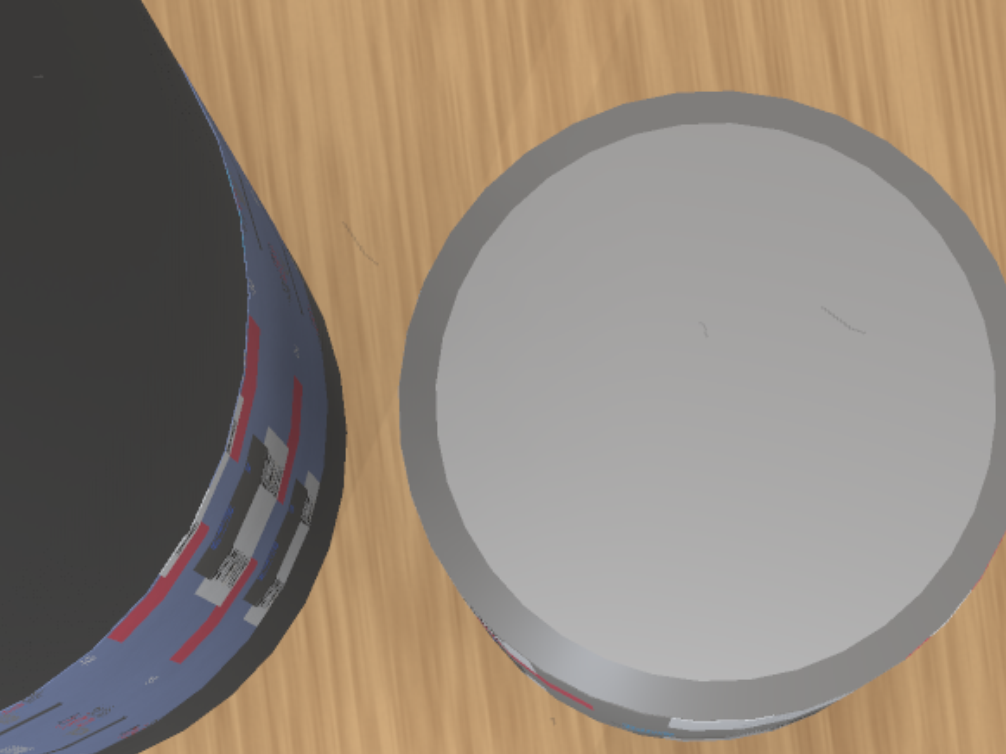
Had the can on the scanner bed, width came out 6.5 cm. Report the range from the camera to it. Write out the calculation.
Physical size ≈ 6.5 cm (your figure)
Edge pixels: (448, 572), (980, 240)
Size in pixels = √((980 − 448)² + (572 − 240)²) = 627 px
Focal length ≈ 4560 px
Depth = focal length × physical size ÷ size in pixels = 4560 × 6.5 ÷ 627 = 47.3 cm
